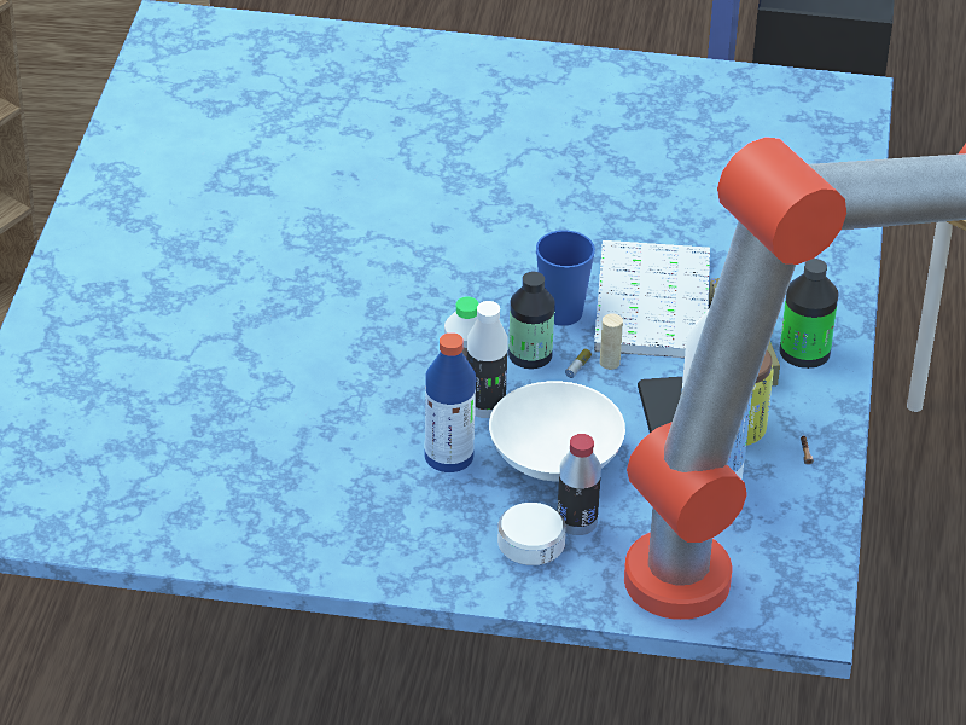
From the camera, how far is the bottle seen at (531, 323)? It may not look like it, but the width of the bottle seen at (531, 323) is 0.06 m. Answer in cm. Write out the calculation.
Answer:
Physical size ≈ 6.0 cm (your figure)
Opposite edges: (509, 319), (553, 321)
Apparent size = sqrt((553 - 509)^2 + (321 - 319)^2) = 44 px
Focal length ≈ 2820 px
Distance from the camera = focal length * physical size / apparent size = 2820 * 6.0 / 44 = 384.5 cm
